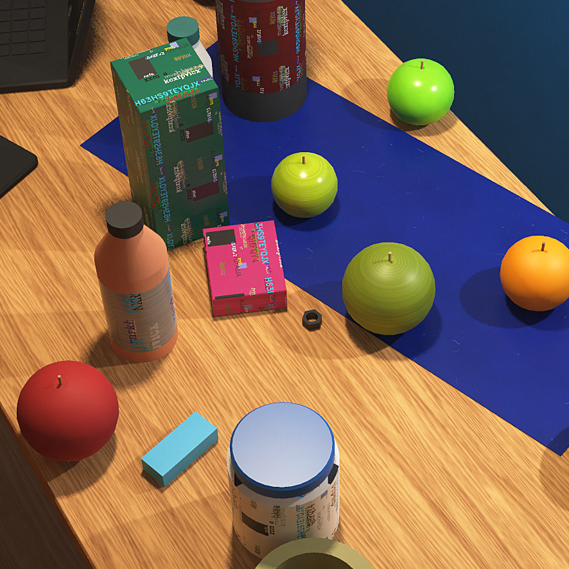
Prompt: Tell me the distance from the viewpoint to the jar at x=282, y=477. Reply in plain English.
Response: Maybe 1049 millimeters.

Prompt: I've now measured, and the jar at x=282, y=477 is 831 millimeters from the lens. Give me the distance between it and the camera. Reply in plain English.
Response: It's 831 millimeters, as stated.

